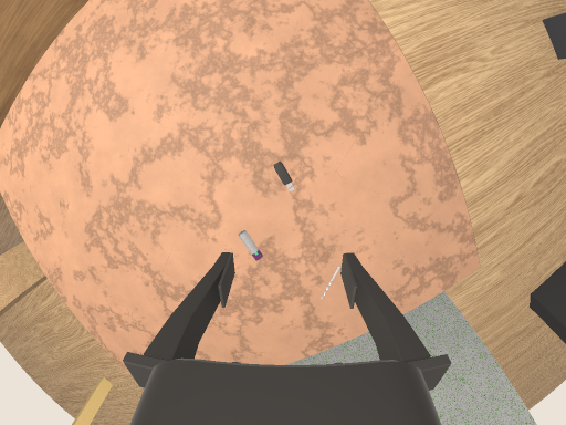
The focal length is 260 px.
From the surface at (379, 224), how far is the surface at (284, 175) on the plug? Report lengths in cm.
16.7

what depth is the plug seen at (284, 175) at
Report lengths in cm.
36.8

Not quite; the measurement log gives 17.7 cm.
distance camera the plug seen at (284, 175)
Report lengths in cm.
17.7

